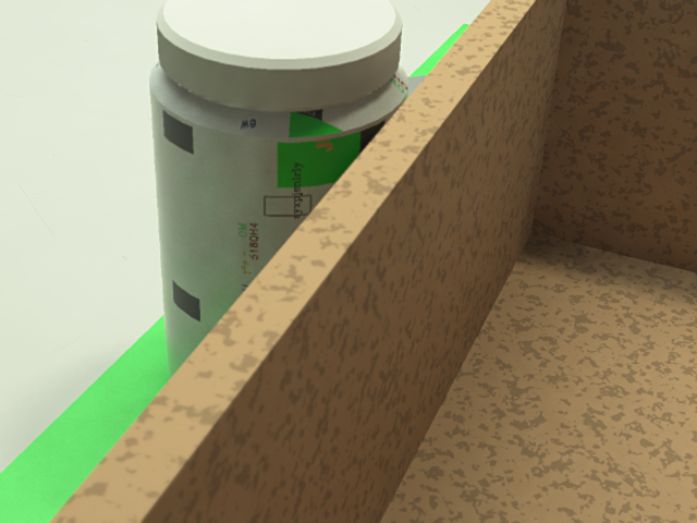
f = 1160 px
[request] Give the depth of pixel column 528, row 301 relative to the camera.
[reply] Looks like 42.8cm.
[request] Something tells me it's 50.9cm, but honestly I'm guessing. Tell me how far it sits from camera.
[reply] About 42.8cm from the camera.
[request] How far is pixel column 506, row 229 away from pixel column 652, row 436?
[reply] Just about 8.9cm.
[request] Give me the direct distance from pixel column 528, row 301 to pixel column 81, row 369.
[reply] My estimate is 16.2cm.
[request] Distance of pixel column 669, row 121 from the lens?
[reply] The camera is 42.1cm from pixel column 669, row 121.
